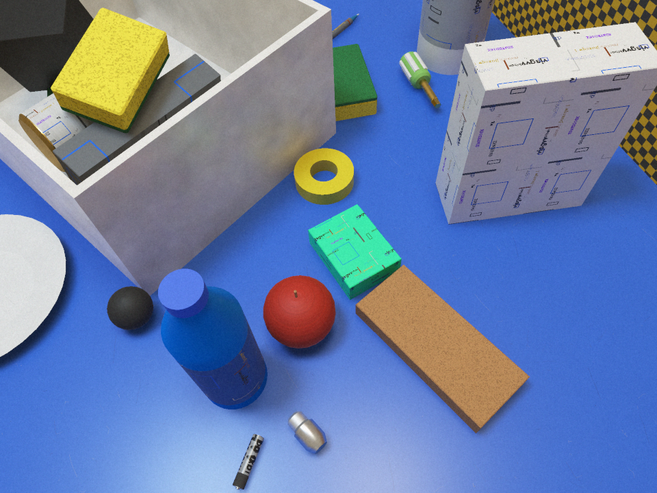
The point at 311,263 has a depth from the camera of 55.4 cm.
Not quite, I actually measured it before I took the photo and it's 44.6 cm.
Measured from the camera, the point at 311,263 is 44.6 cm away.
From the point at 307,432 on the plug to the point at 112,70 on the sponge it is 31.6 cm.
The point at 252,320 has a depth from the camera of 42 cm.
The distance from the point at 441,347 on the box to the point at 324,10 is 27.6 cm.
